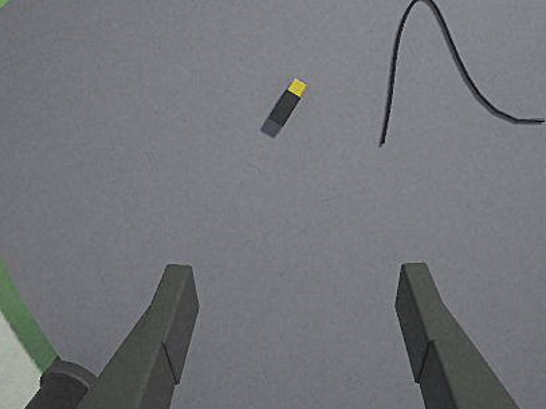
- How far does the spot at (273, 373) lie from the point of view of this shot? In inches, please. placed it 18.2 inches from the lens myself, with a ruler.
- It's 18.2 inches.
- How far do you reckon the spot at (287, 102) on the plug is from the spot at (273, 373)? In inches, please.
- 12 inches
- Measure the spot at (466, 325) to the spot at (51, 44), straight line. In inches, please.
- It comes to 21.8 inches.
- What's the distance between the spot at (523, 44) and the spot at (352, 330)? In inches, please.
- Straight line: 14.1 inches.
